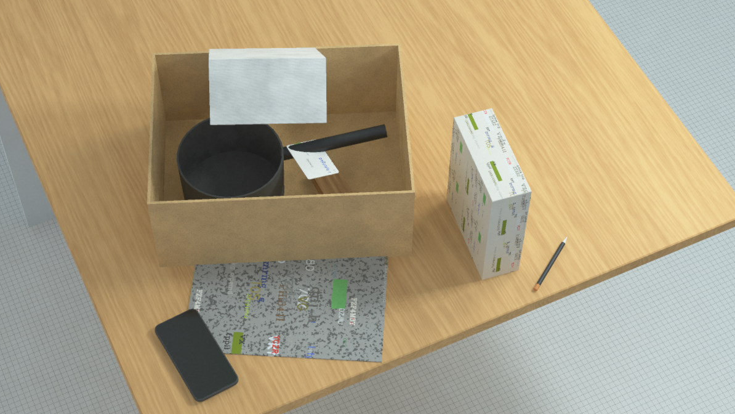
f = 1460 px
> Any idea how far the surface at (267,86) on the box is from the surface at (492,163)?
0.35 metres
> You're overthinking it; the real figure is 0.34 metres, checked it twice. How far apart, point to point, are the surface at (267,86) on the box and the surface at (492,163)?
0.34 metres
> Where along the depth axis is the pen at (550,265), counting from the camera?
2.24 metres
